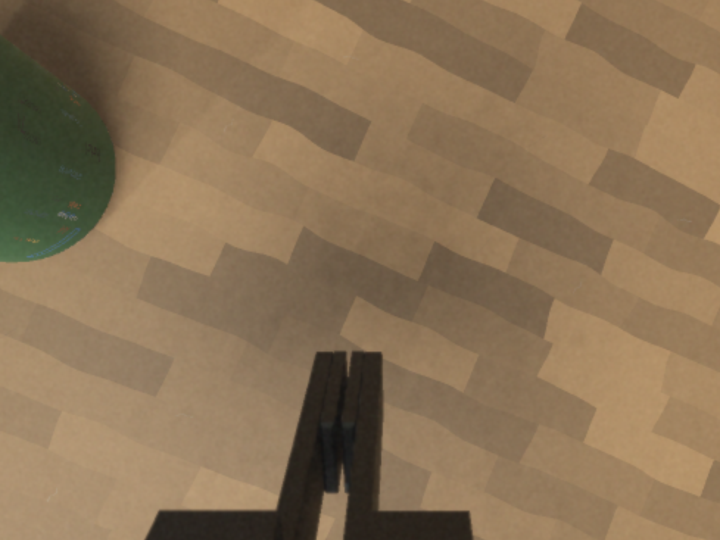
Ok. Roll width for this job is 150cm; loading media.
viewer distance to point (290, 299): 25cm
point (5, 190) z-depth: 17cm
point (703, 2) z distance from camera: 26cm
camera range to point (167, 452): 25cm
